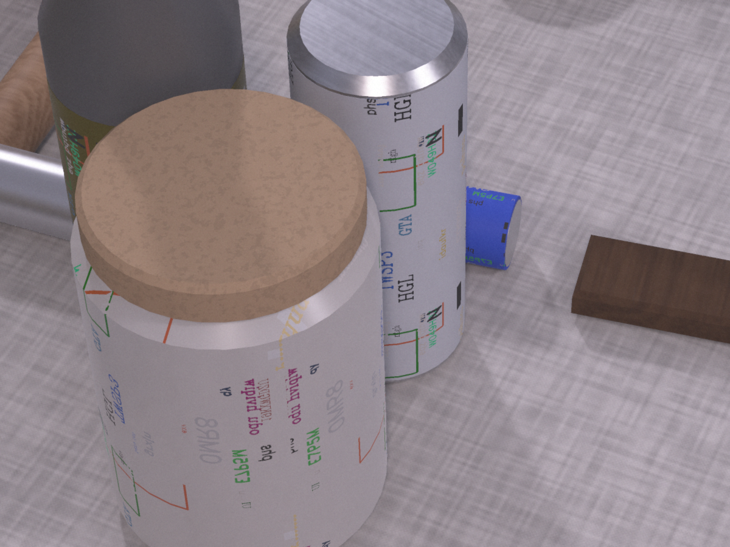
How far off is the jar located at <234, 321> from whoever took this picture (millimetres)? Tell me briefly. Somewhere near 574 mm.
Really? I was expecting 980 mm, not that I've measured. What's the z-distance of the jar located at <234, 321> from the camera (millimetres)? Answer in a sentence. The camera is 574 mm from the jar located at <234, 321>.
